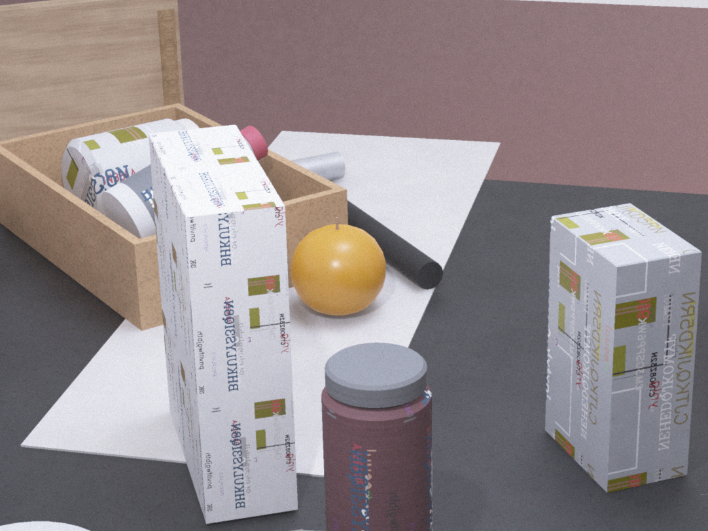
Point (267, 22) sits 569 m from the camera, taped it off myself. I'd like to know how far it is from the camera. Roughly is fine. About 569 cm, going by the photo. Is 569 m a typo?
